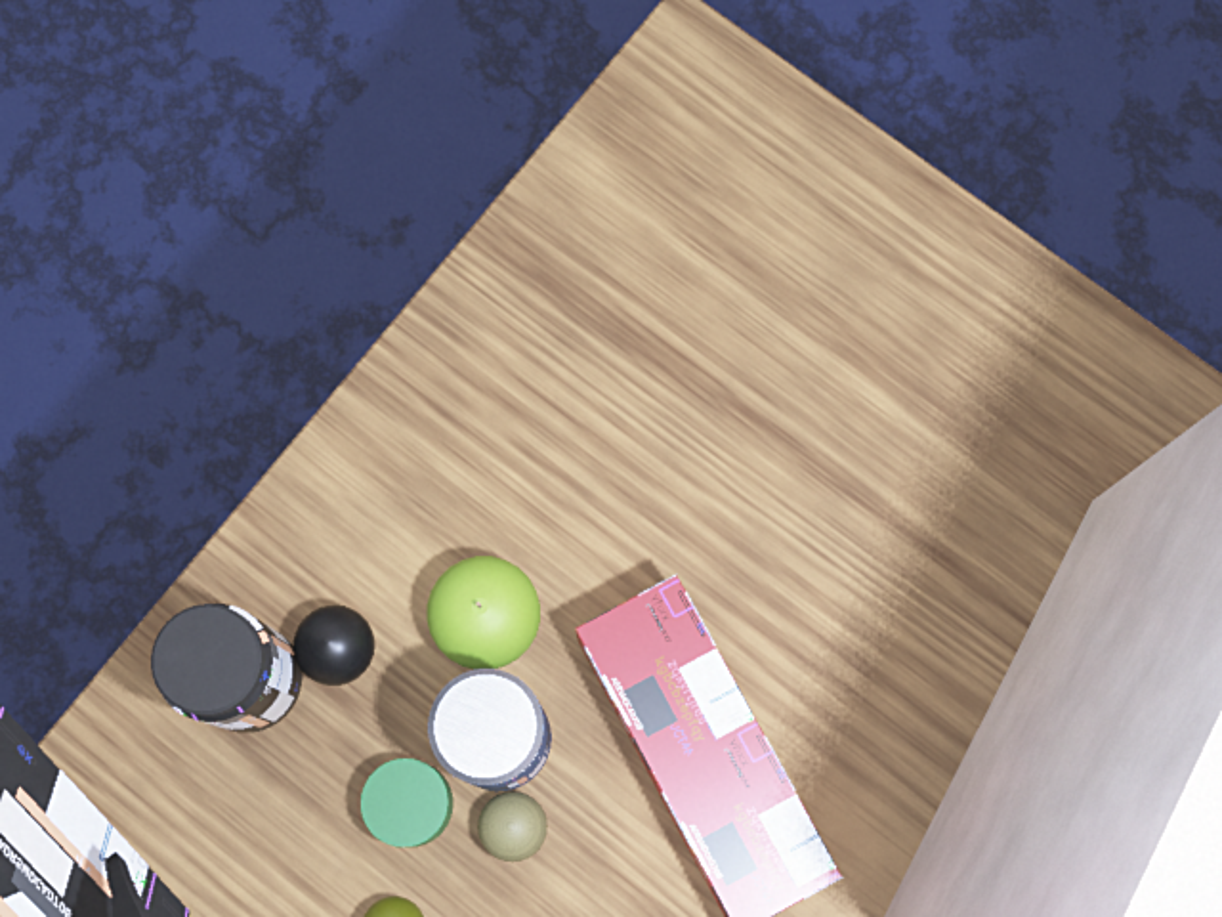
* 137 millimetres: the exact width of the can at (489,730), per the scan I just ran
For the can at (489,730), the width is 137 millimetres.
